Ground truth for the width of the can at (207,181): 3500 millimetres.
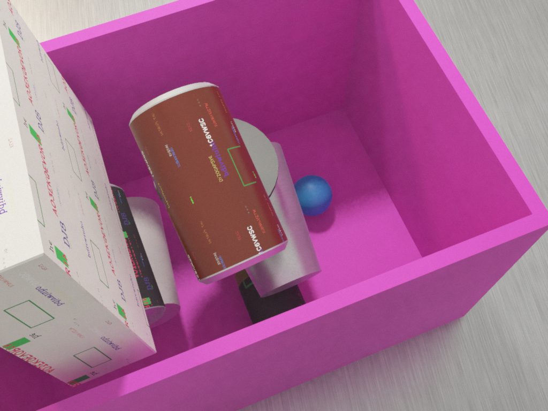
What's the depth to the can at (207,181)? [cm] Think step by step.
3500 millimetres can't be right, so I'll go by the picture.
Actual size ≈ 6.4 cm
Endpoints: (162, 200), (251, 159)
Size in pixels = sqrt((251 - 162)^2 + (200 - 159)^2) = 98 px
Focal length ≈ 660 px
Depth = focal length * actual size / size in pixels = 660 * 6.4 / 98 = 43.1 cm
